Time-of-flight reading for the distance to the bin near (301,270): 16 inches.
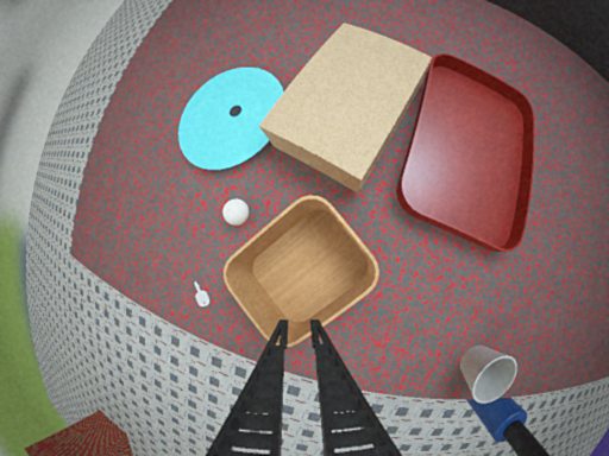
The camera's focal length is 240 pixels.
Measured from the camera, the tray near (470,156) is 14.3 inches away.
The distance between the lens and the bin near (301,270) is 16 inches.
